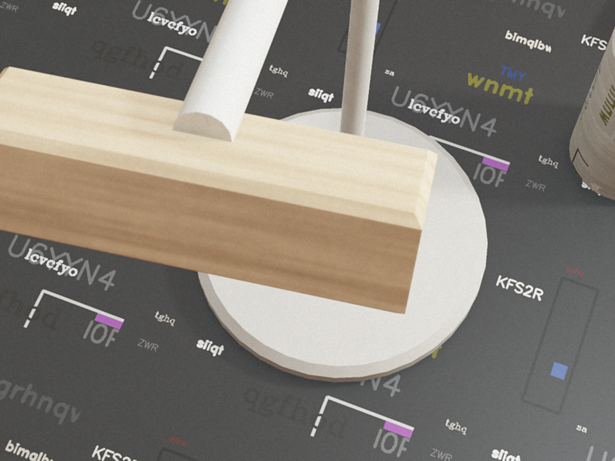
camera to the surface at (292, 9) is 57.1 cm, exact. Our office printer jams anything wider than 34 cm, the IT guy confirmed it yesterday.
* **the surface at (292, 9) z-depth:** 57.1 cm
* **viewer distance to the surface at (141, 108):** 18.1 cm
